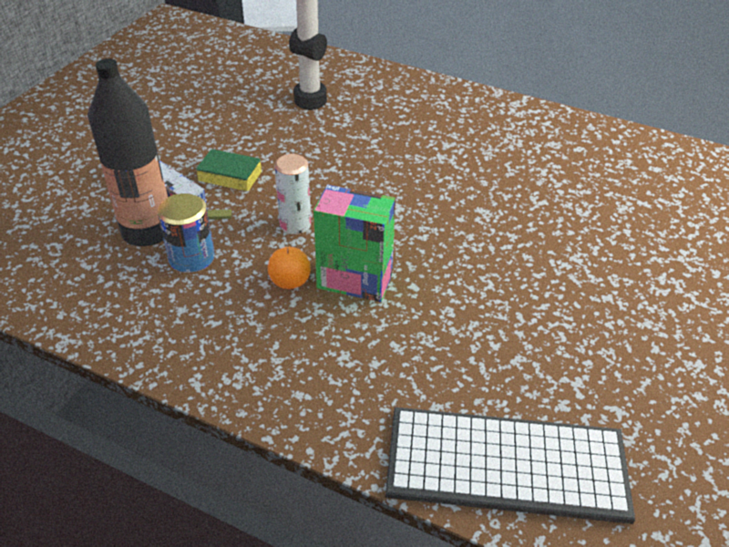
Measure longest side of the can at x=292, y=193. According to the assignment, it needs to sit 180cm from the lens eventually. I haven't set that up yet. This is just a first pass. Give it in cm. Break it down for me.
Depth ≈ 124.8 cm
Edge pixels: (290, 154), (296, 233)
Size in the image = √((296 - 290)² + (233 - 154)²) = 79 px
Focal length ≈ 760 px
True size = depth · size in the image / focal length = 124.8 · 79 / 760 = 13.0 cm
